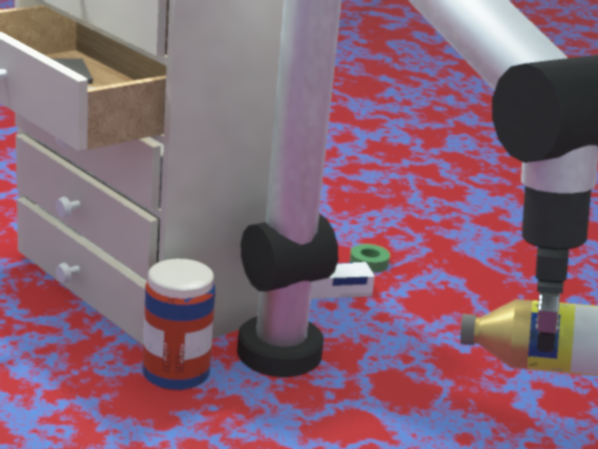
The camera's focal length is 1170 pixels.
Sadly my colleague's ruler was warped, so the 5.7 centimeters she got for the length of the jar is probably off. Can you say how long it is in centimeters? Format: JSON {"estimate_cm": 16.6}
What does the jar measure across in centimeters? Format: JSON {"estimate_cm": 8.4}
